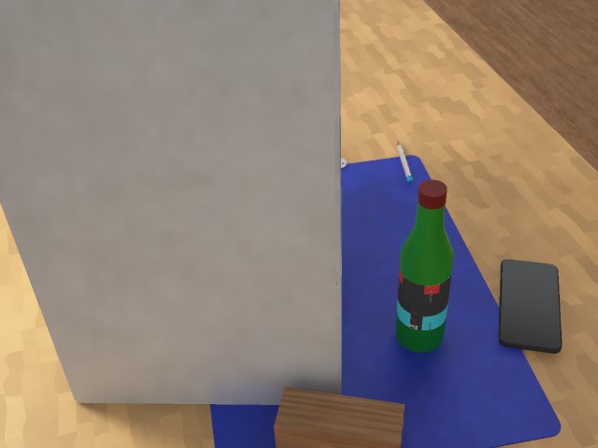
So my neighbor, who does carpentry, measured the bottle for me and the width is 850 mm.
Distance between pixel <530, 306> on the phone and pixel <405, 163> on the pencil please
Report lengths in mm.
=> 343 mm
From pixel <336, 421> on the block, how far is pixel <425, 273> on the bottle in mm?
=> 188 mm
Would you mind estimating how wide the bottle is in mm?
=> That 850 mm doesn't fit this picture. I'd estimate 57 mm.
